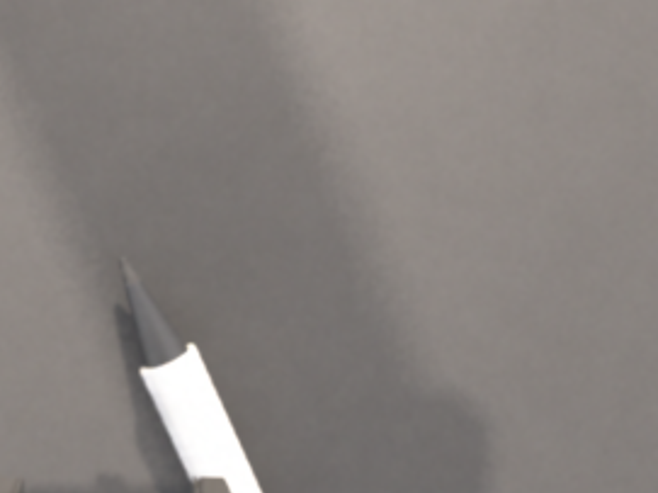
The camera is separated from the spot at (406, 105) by 7.8 inches.
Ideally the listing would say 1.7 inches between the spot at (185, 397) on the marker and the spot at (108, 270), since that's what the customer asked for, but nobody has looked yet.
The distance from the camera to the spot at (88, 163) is 7.1 inches.
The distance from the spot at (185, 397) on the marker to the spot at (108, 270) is 1.6 inches.
